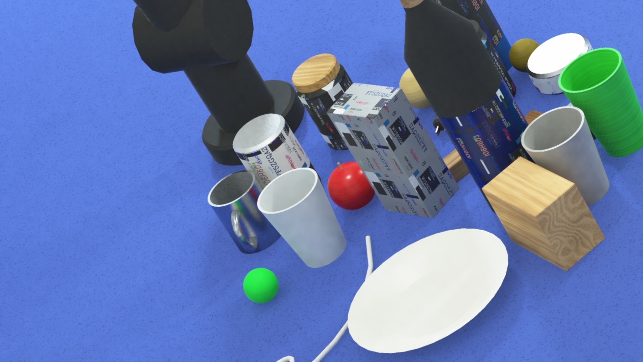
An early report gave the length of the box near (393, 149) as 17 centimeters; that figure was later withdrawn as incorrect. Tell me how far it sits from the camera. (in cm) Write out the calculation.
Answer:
Physical size: about 18.9 cm
Opposite edges: (353, 83), (434, 216)
Size in pixels = sqrt((434 - 353)^2 + (216 - 83)^2) = 156 px
Focal length: about 2690 px
Depth = focal length * physical size / size in pixels = 2690 * 18.9 / 156 = 325.9 cm
